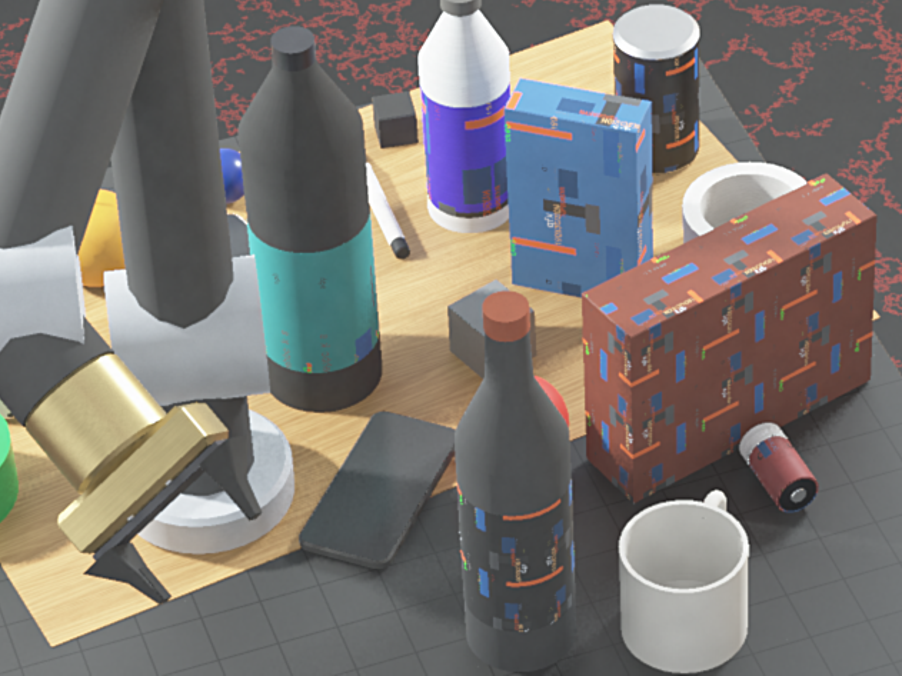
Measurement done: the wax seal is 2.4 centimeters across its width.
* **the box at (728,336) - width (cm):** 23
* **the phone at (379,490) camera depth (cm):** 277
